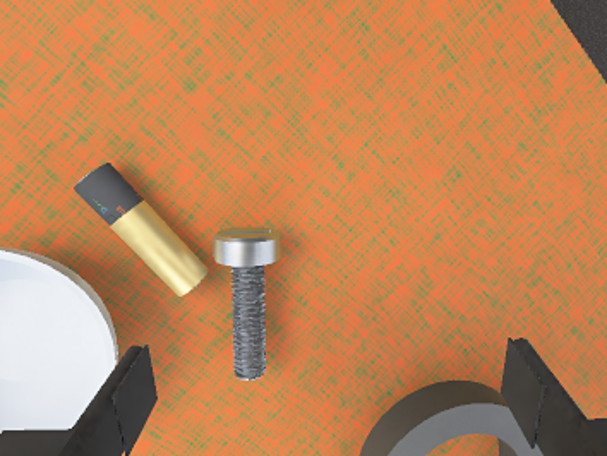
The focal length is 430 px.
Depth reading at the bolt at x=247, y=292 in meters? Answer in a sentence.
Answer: It's 0.199 meters away.
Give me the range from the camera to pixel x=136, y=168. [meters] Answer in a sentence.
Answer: I'd estimate 0.203 meters.
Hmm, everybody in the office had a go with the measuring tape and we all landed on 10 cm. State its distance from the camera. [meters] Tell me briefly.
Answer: Depth: 0.1 meters.
